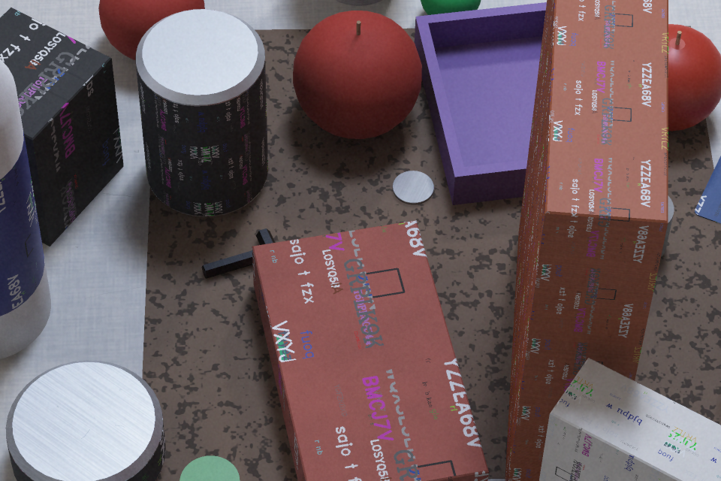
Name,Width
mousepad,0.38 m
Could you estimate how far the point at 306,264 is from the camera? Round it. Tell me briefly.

1.23 m, roughly.

